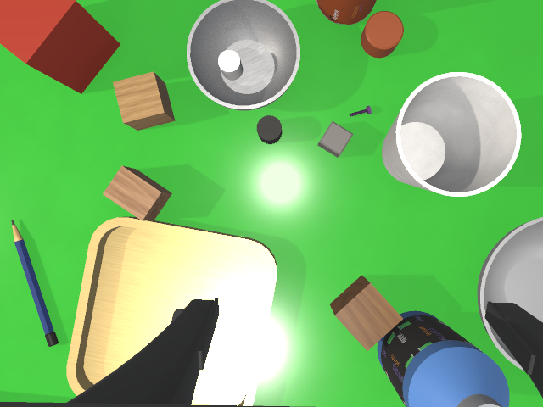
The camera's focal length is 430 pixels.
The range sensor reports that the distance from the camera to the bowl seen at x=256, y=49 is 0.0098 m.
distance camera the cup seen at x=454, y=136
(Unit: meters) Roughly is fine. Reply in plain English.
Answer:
Looks like 0.35 m.
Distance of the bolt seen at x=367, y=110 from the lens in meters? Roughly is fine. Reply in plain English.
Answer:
It's 0.37 m away.
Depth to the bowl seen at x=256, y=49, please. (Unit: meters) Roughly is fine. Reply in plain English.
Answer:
That 0.0098 m doesn't fit this picture. I'd estimate 0.38 m.
